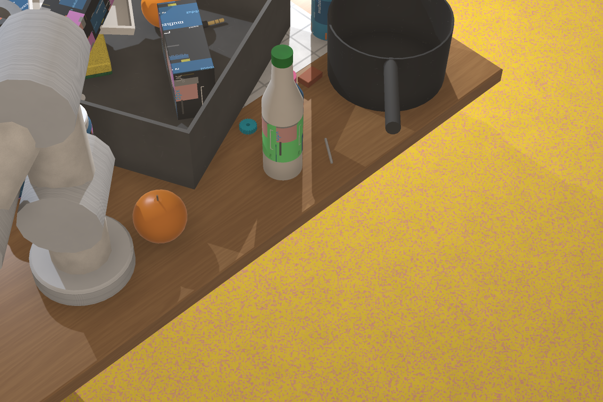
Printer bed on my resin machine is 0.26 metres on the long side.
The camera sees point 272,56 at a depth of 1.48 metres.
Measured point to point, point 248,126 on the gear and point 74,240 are 0.41 metres apart.
